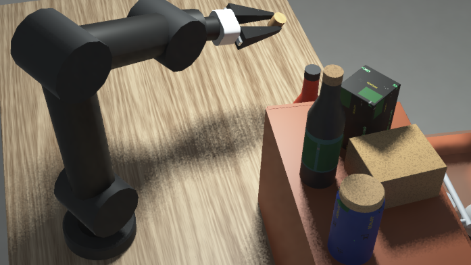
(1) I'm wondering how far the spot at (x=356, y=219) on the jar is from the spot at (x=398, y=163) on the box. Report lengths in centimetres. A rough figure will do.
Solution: 18 centimeters
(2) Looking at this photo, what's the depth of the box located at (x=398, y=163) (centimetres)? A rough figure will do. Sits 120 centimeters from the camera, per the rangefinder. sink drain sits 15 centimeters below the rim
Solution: 120 centimeters
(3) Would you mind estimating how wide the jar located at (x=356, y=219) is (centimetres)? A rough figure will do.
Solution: 6 centimeters
